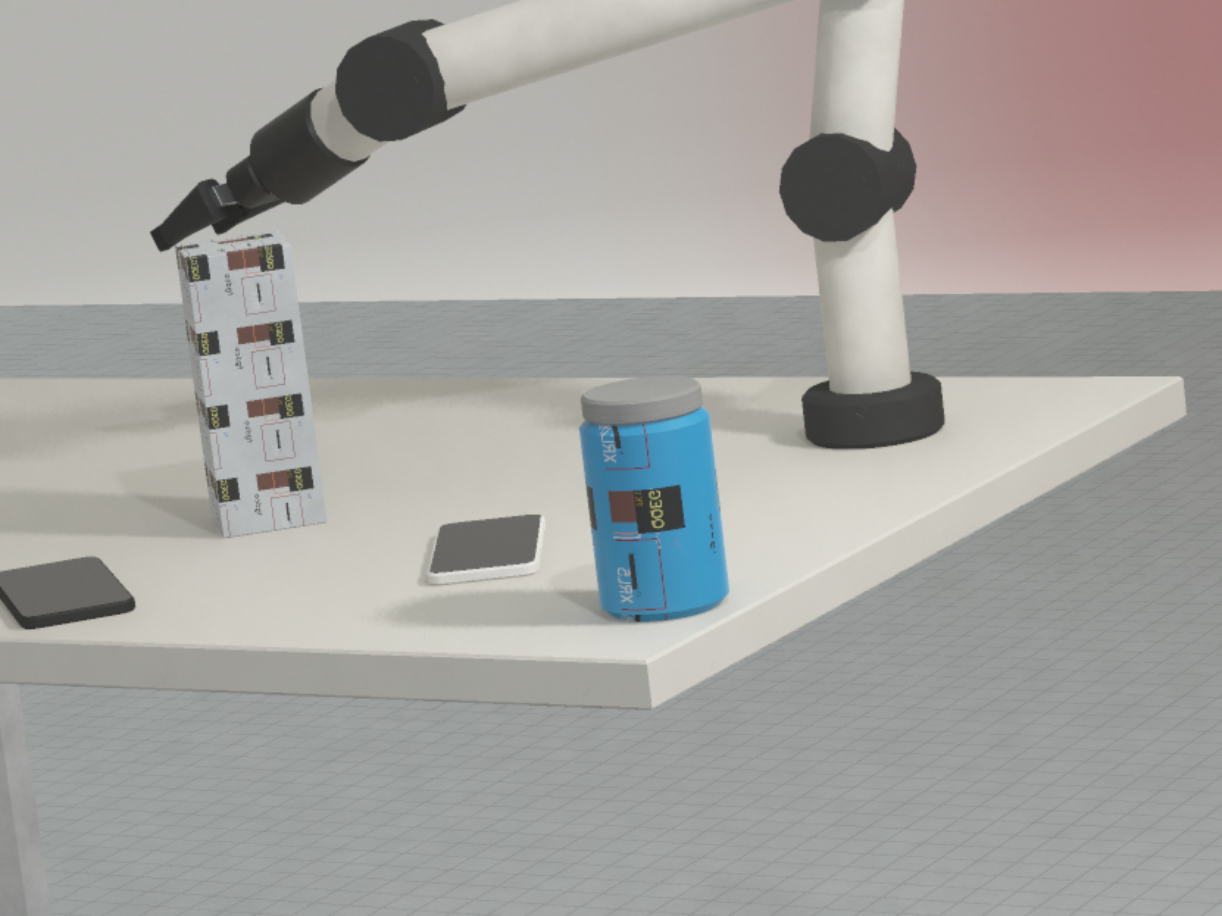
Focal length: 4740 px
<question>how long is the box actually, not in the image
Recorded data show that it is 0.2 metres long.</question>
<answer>0.2 metres</answer>
